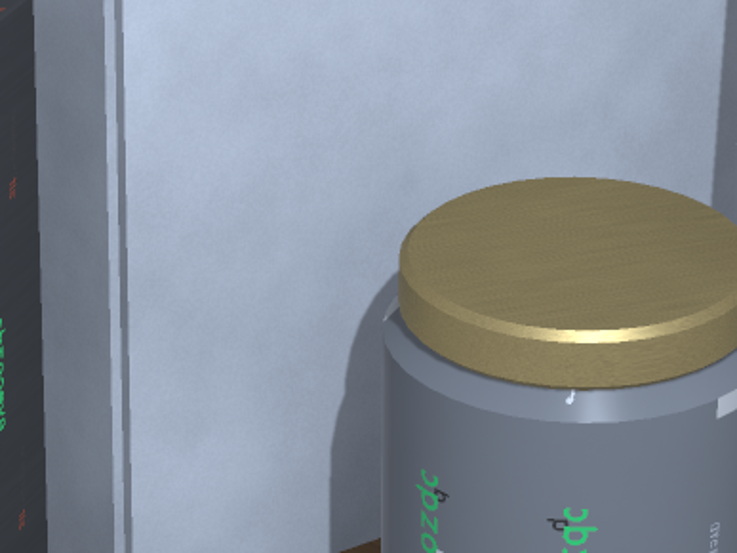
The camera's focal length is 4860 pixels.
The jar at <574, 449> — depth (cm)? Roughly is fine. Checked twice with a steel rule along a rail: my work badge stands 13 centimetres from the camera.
108 centimetres
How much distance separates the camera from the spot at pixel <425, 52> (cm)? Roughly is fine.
114 centimetres
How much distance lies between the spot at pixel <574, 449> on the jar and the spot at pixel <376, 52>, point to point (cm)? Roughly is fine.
11 centimetres
